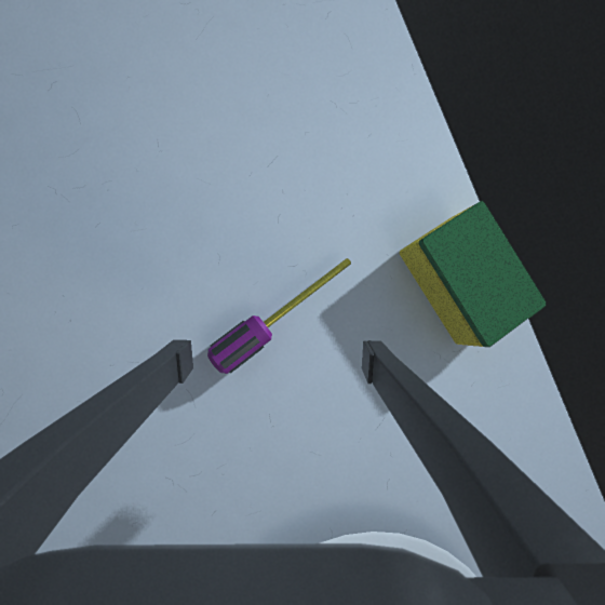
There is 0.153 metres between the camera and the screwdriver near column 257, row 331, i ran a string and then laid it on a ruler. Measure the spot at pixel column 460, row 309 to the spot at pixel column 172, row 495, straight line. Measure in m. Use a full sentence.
The spot at pixel column 460, row 309 and the spot at pixel column 172, row 495 are 0.171 metres apart.

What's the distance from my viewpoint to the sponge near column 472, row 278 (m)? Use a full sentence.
Seen from the camera, the sponge near column 472, row 278 lies at a depth of 0.159 metres.

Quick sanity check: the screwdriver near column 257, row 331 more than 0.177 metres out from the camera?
nope

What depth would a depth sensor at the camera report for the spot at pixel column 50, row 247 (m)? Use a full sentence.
The depth of the spot at pixel column 50, row 247 is 0.158 metres.

